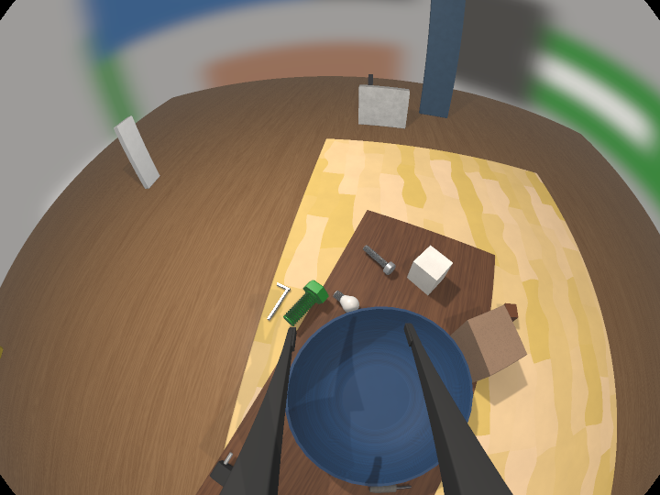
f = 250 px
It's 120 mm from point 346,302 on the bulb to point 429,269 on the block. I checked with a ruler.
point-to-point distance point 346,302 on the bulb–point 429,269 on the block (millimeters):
120
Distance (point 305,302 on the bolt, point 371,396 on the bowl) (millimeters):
147
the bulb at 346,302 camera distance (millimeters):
320
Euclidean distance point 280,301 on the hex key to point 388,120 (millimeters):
2332
